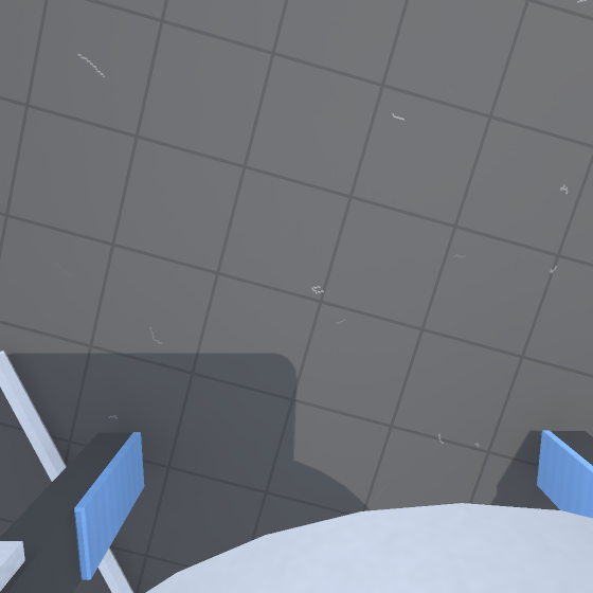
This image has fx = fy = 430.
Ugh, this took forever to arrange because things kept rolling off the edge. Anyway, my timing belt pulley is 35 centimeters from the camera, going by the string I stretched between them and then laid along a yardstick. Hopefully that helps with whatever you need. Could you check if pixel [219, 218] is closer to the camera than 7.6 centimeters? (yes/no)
No

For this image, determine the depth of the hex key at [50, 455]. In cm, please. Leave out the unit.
9.6

